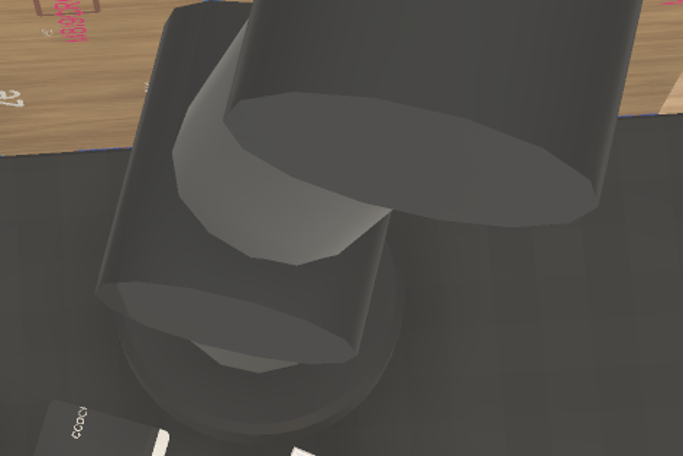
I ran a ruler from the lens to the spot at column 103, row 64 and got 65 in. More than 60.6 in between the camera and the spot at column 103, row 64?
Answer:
yes
